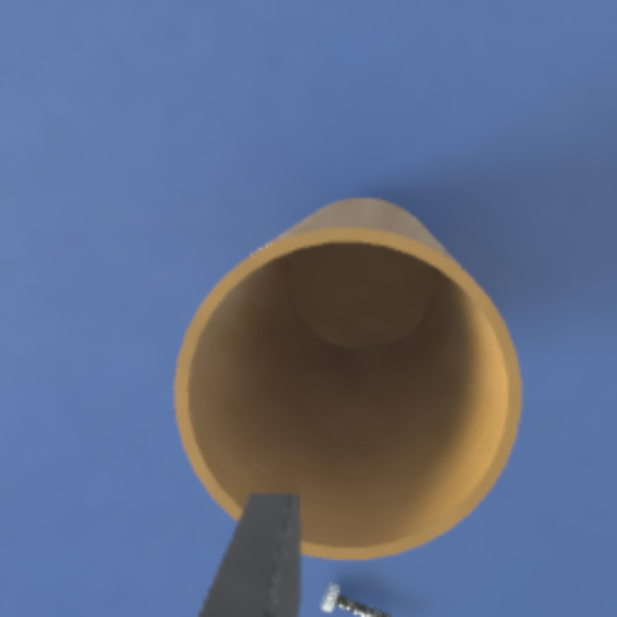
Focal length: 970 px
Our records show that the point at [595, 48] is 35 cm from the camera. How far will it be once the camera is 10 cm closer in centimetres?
25 cm

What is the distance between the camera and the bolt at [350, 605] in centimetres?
around 41.1 cm

